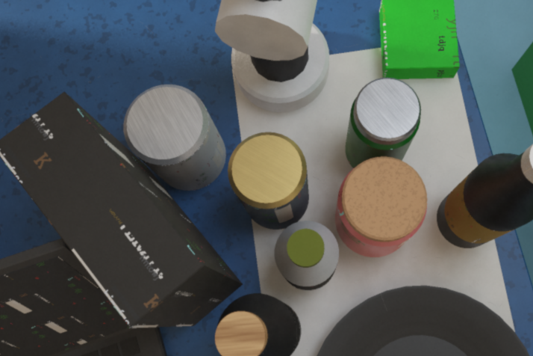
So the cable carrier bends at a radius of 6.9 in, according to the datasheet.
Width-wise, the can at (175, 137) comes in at 3 in.
